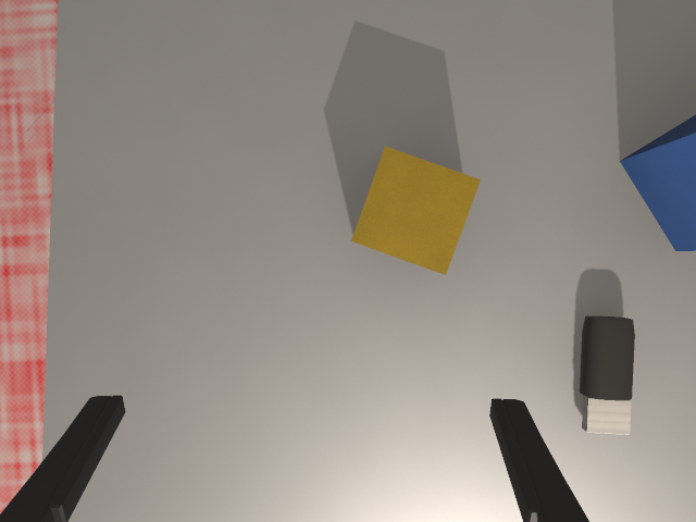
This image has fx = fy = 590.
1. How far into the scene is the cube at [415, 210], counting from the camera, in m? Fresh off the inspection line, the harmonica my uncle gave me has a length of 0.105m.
0.213m.
